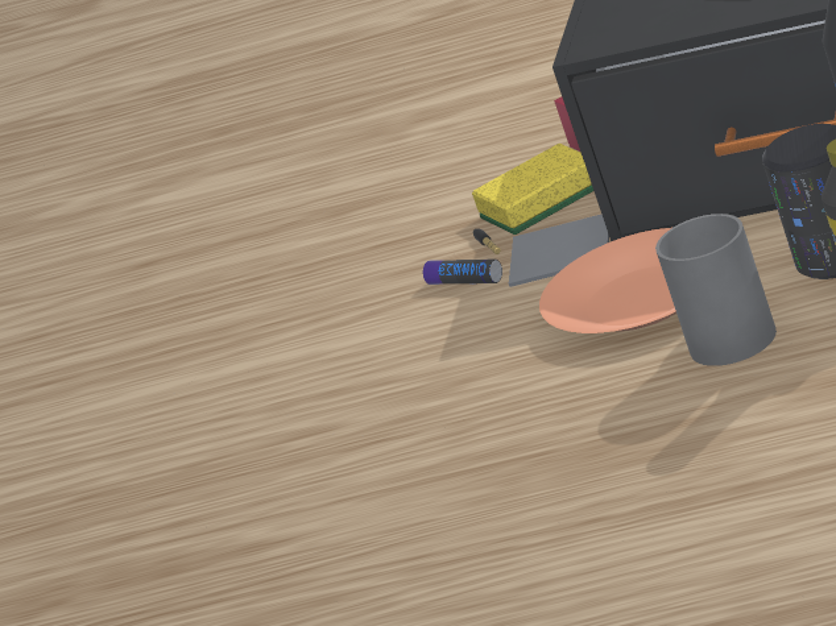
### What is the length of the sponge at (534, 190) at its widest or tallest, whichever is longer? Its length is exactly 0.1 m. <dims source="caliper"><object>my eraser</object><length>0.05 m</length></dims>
0.1 m

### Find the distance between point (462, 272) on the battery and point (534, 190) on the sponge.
0.11 m

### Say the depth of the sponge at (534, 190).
3.48 m

